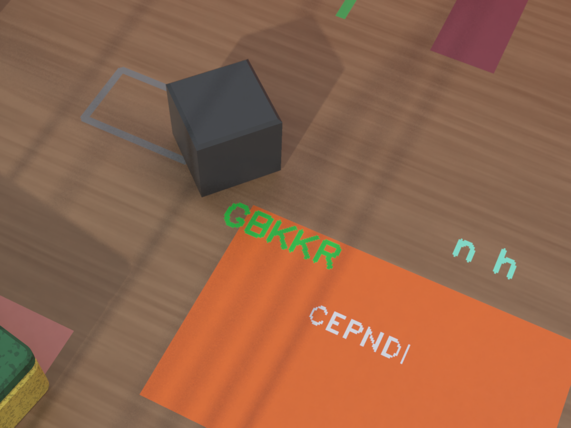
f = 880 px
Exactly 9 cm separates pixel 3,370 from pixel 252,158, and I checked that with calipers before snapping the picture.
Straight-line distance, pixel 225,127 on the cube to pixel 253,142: 1 cm.
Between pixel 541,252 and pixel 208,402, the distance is 10 cm.
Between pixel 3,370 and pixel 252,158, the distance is 9 cm.
